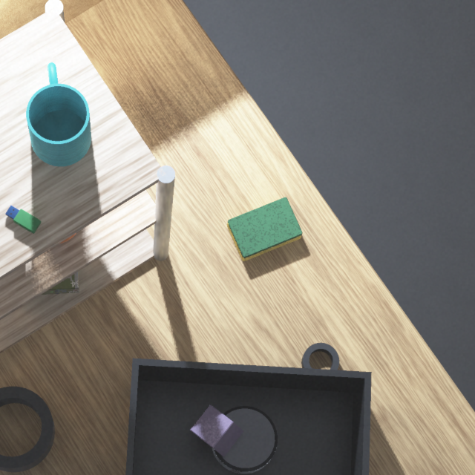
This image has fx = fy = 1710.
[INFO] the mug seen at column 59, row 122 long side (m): 0.11
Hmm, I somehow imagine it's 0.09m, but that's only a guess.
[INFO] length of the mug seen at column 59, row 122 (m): 0.11
